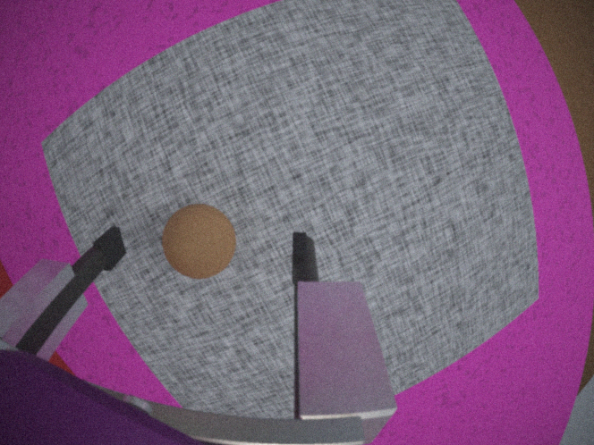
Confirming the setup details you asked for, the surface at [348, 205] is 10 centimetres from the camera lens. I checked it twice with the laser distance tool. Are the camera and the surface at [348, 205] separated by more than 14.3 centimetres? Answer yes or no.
no
